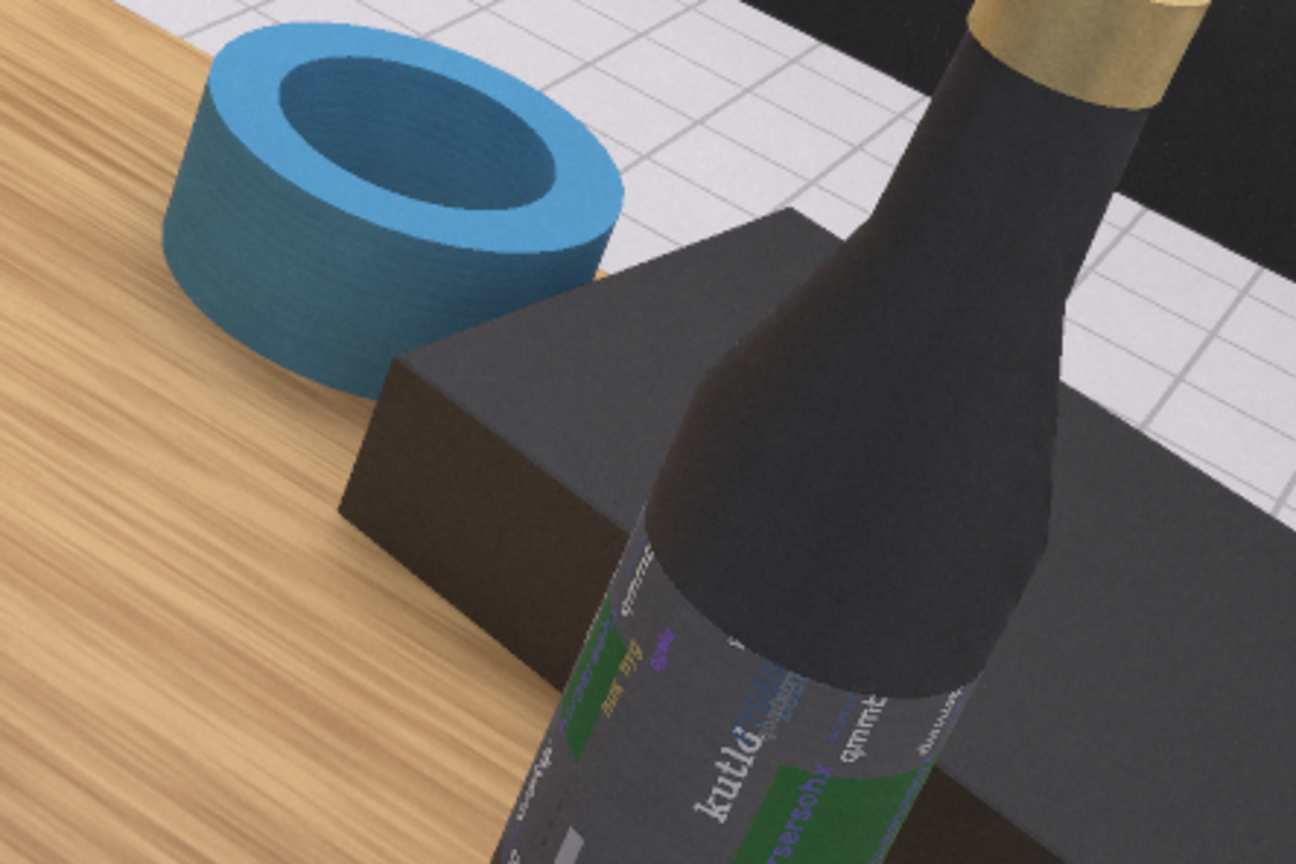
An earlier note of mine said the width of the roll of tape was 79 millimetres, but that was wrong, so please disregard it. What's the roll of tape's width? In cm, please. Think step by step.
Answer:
Distance from the camera ≈ 67.1 cm
Edge pixels: (186, 150), (582, 282)
Span in pixels = sqrt((582 - 186)^2 + (282 - 150)^2) = 417 px
Focal length ≈ 2640 px
Real span = distance from the camera * span in pixels / focal length = 67.1 * 417 / 2640 = 10.6 cm
